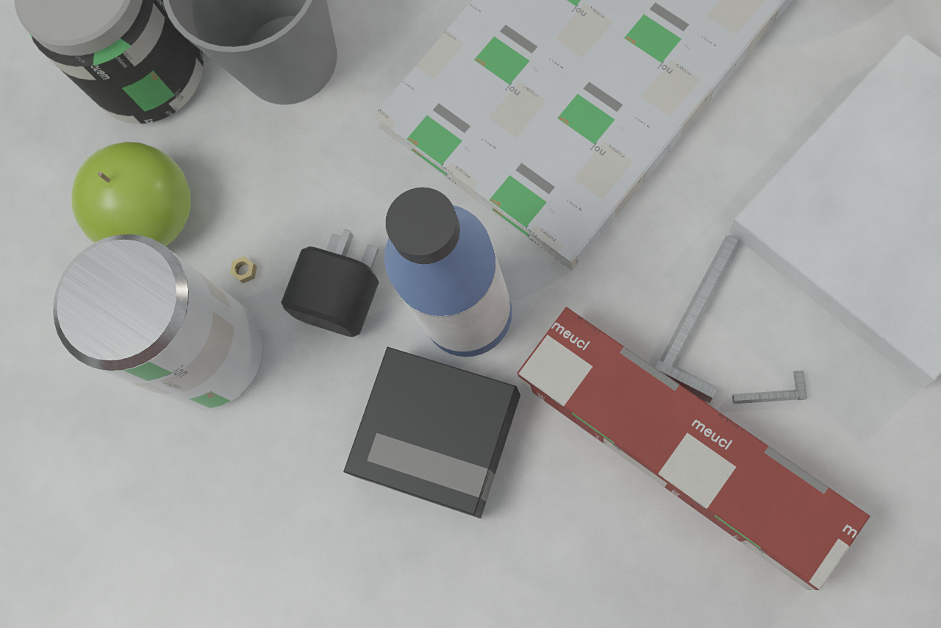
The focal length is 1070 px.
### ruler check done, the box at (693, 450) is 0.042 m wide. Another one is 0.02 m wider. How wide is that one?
0.062 m.

